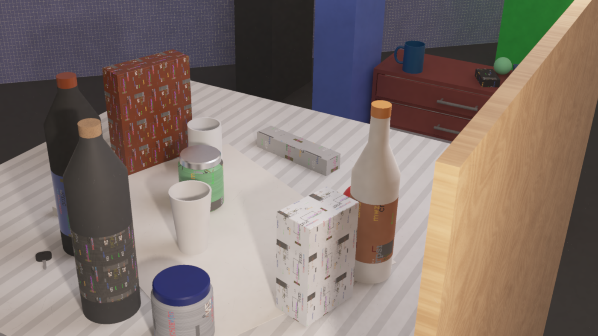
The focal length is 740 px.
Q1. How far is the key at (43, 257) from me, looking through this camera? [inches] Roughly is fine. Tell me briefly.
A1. Close to 49in.

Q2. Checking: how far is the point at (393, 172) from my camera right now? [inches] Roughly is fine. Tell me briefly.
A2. 44in from the camera.

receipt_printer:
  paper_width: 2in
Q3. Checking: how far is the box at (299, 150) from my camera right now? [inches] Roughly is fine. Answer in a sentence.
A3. That's 61in.

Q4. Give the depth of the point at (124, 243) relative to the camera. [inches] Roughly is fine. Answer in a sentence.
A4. The camera is 42in from the point at (124, 243).

